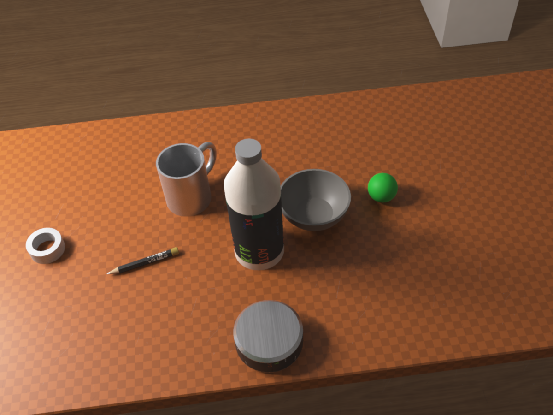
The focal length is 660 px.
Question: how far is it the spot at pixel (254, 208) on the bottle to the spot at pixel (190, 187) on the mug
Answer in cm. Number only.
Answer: 15.6

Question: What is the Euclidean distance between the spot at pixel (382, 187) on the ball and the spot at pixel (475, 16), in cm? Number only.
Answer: 142.3

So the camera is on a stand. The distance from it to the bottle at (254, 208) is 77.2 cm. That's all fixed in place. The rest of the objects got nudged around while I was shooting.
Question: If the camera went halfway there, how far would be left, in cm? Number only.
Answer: 38.6

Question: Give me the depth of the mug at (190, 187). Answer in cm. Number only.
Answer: 89.1

